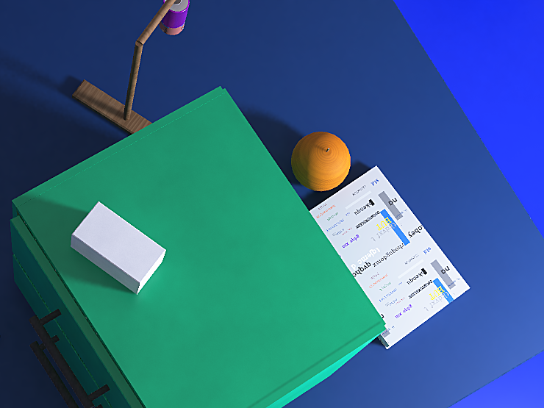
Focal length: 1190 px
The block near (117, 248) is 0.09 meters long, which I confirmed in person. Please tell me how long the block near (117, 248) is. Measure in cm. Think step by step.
Physical size = 9.0 cm (from the question)
No estimate is needed, so the answer is 9.0 cm.
